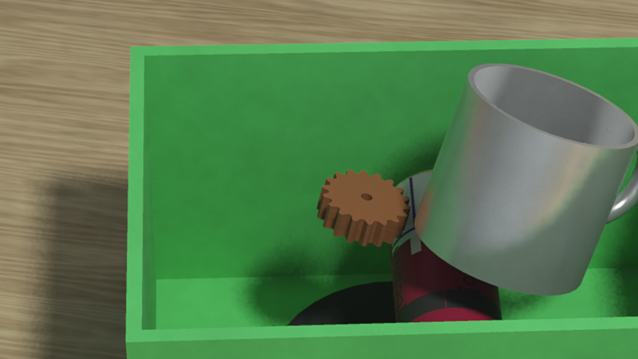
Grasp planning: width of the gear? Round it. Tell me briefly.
Around 5 cm across.
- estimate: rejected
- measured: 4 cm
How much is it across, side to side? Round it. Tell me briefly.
4 cm wide.
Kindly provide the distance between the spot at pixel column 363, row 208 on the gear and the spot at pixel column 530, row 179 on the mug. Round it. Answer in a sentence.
I get 10 cm.
